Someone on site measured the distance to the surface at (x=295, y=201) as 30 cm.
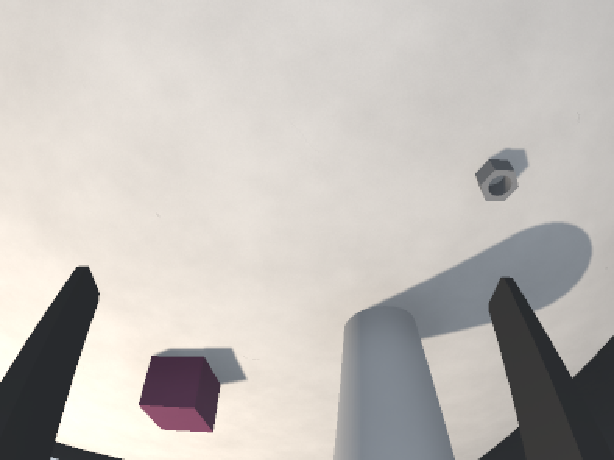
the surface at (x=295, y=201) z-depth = 30 cm
